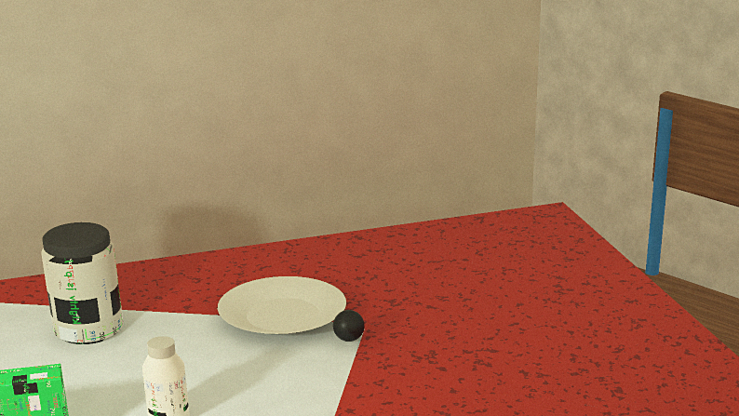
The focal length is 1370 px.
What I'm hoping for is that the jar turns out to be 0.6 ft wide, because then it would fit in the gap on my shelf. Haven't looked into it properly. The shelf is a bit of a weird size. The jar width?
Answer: 0.3 ft
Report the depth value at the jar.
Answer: 5.5 ft
